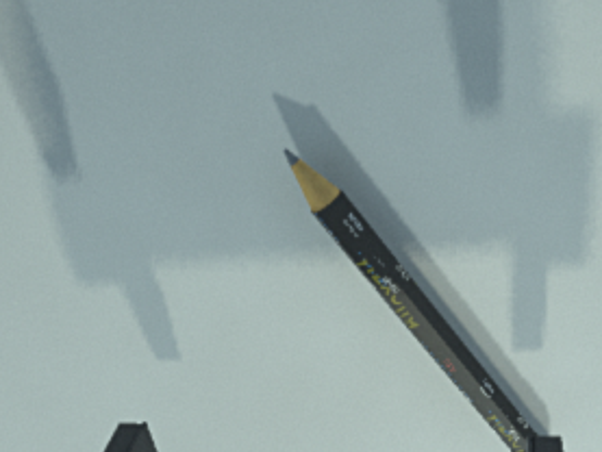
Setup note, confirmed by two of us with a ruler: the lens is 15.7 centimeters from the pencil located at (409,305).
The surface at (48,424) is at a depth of 20.8 centimeters.
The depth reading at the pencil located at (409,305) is 15.7 centimeters.
